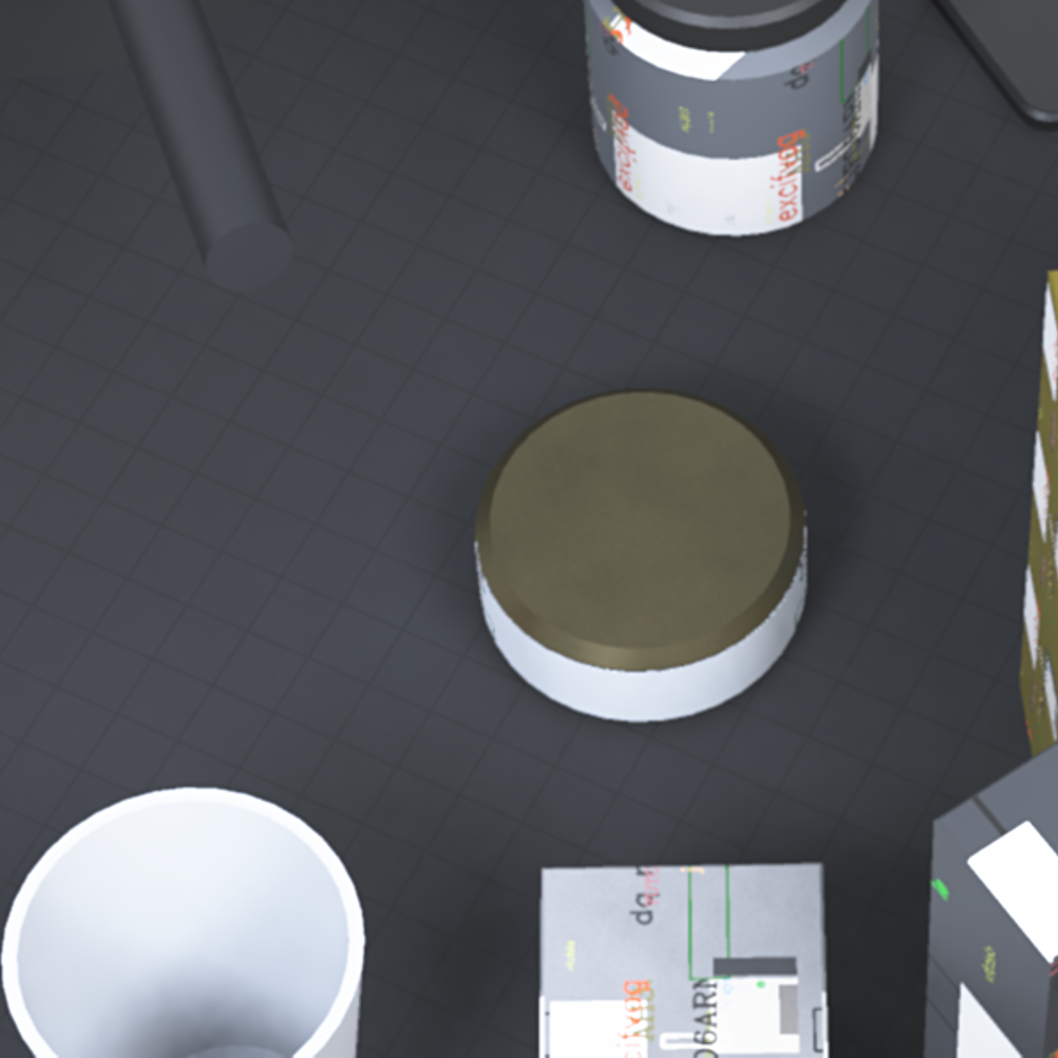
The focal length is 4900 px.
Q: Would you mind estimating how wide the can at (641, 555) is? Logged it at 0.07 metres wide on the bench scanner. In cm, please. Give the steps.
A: Physical size = 7.0 cm (given)
So the width is 7.0 cm.
